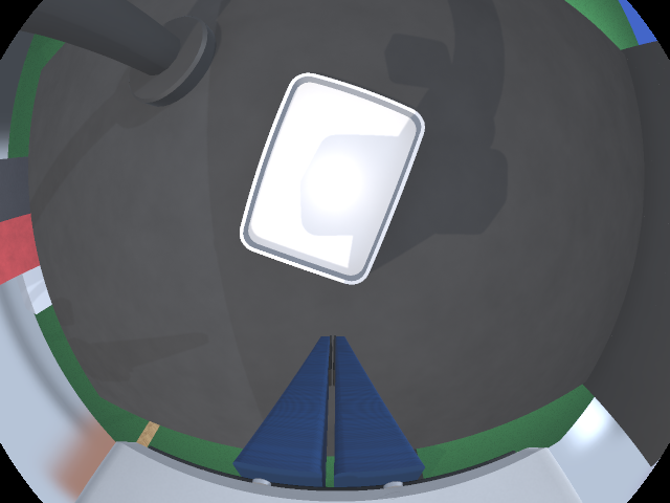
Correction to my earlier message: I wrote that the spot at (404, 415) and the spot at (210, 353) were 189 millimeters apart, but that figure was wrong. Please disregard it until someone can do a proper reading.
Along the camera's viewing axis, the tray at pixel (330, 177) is 166 millimeters out.
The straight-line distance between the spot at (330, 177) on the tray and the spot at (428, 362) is 200 millimeters.
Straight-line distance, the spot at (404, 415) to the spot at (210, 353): 240 millimeters.
